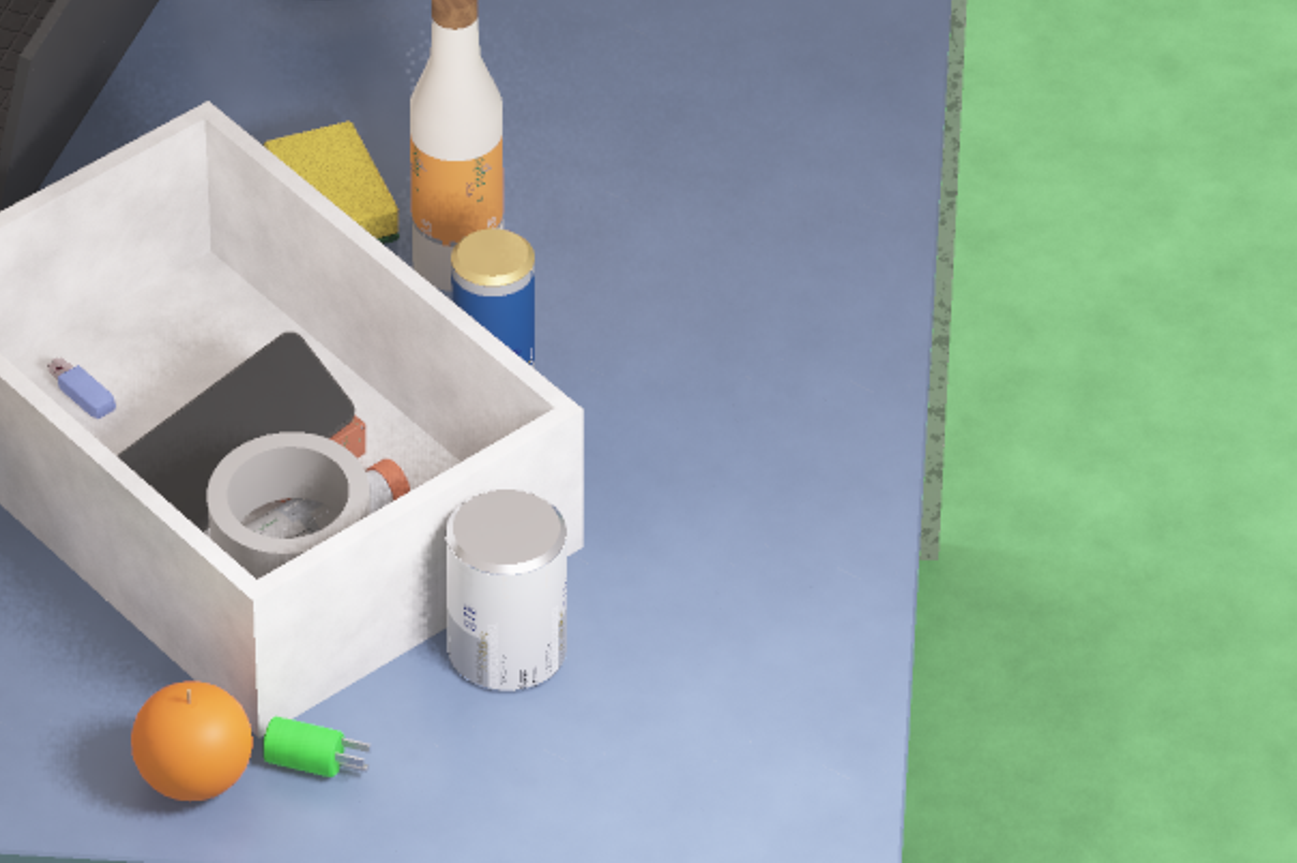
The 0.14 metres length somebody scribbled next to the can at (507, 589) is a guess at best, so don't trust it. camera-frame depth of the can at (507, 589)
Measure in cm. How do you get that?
Actual span ≈ 12.6 cm
Opposite edges: (506, 490), (506, 690)
Span in pixels = 690 - 490 = 200 px
Focal length ≈ 6970 px
Distance = focal length * actual span / span in pixels = 6970 * 12.6 / 200 = 439.1 cm
